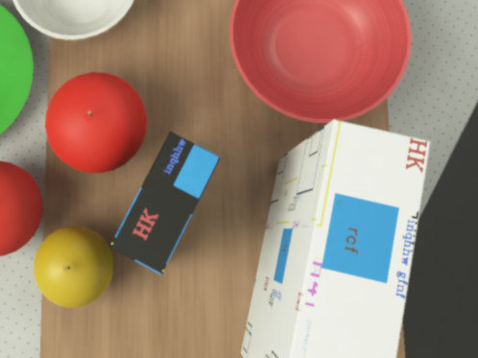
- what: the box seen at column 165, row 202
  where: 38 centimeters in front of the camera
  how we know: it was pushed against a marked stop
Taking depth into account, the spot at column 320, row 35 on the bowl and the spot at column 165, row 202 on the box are 21.1 centimeters apart.
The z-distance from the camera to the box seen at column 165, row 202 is 38 centimeters.
